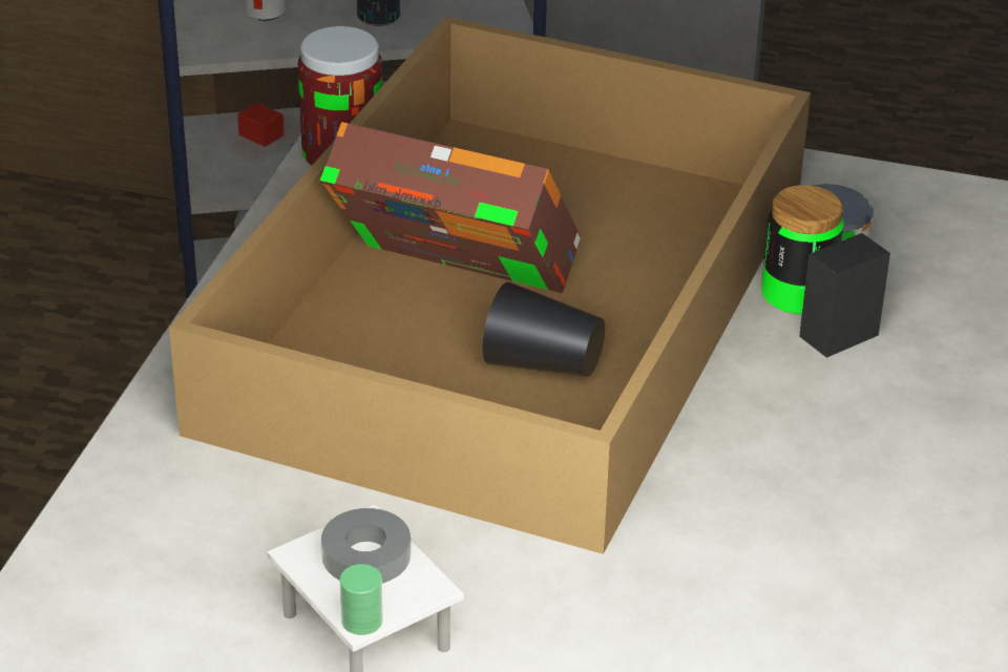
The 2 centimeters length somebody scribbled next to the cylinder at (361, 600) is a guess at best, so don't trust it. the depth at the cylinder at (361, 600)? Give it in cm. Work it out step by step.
True span ~ 5.3 cm
Endpoints: (360, 564), (362, 634)
Apparent span = sqrt((362 - 360)**2 + (634 - 564)**2) = 70 px
Focal length ~ 2210 px
Distance from the camera = focal length * true span / apparent span = 2210 * 5.3 / 70 = 167.3 cm
